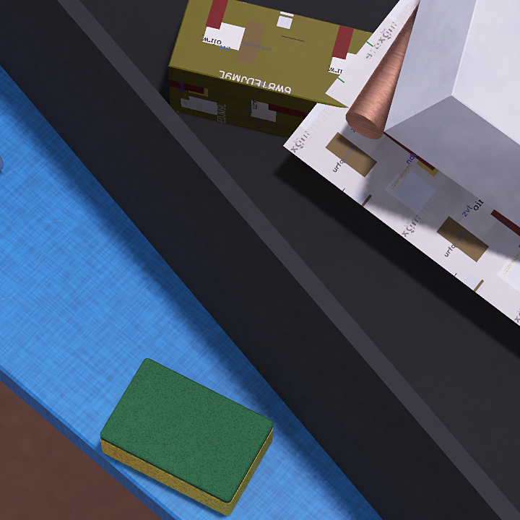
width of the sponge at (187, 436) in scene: 0.2ft
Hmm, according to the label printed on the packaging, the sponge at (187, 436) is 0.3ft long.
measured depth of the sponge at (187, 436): 5.4ft
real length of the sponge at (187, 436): 0.3ft
